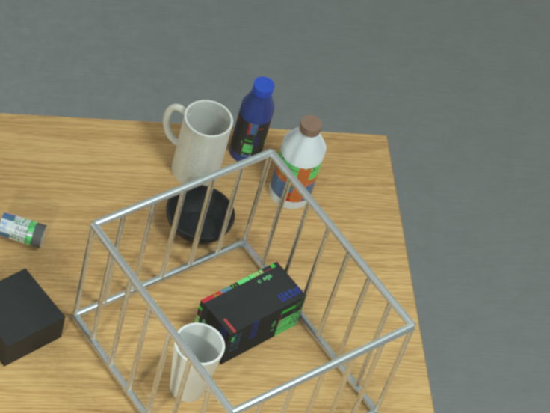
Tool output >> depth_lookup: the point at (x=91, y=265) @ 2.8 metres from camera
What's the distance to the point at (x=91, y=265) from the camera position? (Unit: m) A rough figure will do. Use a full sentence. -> The point at (x=91, y=265) is at a depth of 2.8 metres.
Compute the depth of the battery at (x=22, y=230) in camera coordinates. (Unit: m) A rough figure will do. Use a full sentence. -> The distance between the lens and the battery at (x=22, y=230) is 2.8 metres.
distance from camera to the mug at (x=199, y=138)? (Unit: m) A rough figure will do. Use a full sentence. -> The mug at (x=199, y=138) is at a depth of 2.8 metres.
